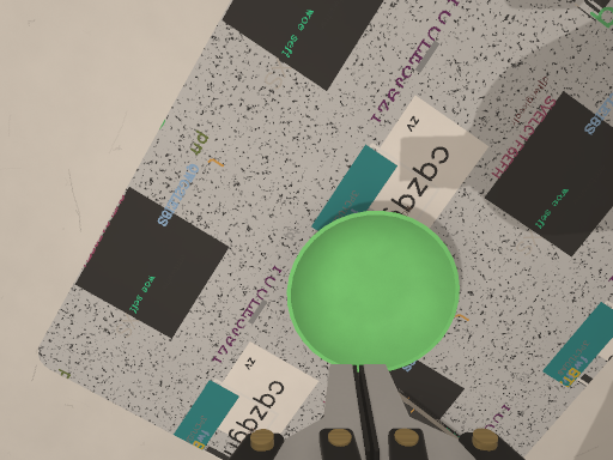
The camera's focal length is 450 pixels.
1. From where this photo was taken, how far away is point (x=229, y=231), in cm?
35.8
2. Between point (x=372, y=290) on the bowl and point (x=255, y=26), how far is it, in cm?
21.7
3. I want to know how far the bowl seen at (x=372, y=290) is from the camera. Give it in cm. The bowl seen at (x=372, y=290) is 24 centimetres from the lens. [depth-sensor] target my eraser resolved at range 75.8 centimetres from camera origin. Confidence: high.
24
